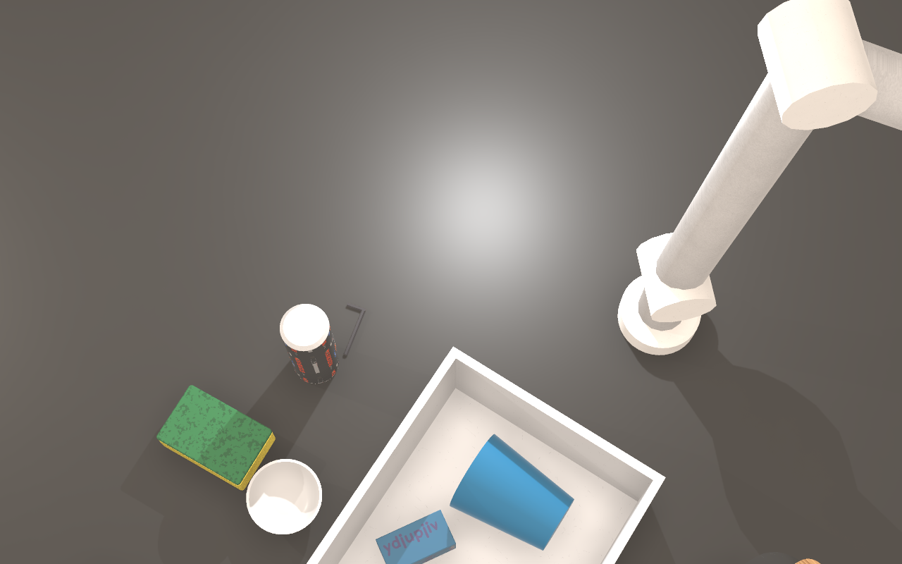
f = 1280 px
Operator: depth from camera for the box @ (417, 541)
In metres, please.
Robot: about 1.37 m
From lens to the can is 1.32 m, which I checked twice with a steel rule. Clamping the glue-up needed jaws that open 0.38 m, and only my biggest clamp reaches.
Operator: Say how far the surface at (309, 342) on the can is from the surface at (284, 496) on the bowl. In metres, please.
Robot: about 0.19 m
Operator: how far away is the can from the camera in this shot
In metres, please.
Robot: 1.32 m
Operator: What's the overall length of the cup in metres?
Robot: about 0.11 m
